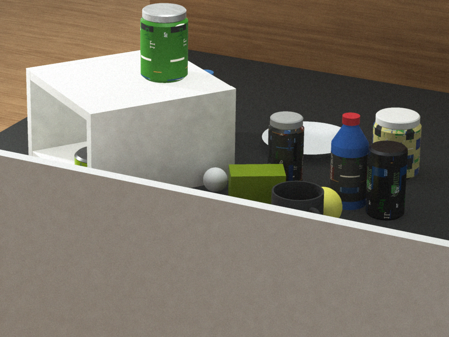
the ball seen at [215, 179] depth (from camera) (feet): 10
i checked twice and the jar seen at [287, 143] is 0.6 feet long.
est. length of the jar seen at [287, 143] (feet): 0.6
